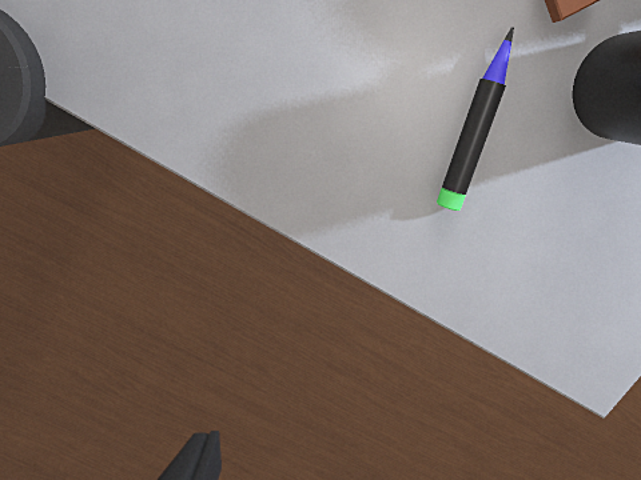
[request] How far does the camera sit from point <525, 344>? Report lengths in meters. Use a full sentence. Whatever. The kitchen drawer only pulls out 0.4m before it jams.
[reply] The scene depth at point <525, 344> is 0.379m.
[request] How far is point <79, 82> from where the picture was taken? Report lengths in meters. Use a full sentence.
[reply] Point <79, 82> sits 0.331m from the camera.
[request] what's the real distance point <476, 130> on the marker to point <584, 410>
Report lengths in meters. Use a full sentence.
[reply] In the real scene, point <476, 130> on the marker and point <584, 410> are separated by 1.23m, point to point.
